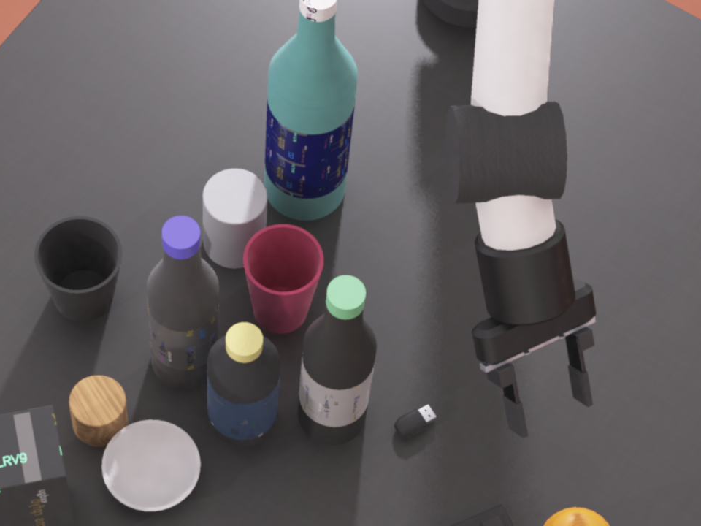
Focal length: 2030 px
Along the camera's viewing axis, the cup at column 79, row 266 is 1.8m out.
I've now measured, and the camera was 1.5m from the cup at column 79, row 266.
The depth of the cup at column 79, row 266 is 1.5m.
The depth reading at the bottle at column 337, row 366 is 1.3m.
